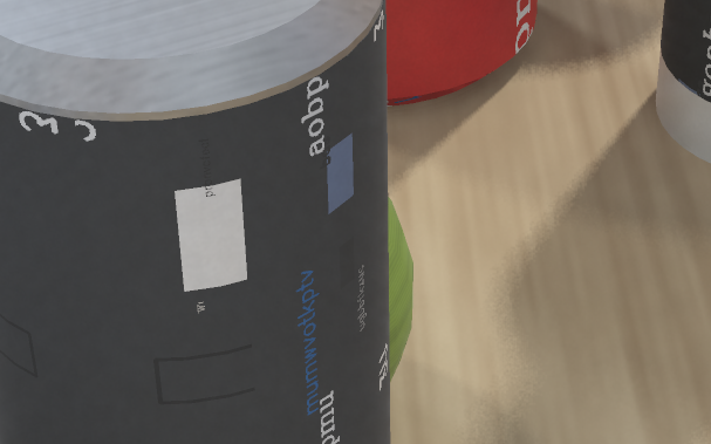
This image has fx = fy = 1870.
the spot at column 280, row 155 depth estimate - 0.201 m.
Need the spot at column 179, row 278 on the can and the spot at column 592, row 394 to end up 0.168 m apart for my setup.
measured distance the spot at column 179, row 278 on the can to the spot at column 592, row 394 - 0.158 m.
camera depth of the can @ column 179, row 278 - 0.205 m.
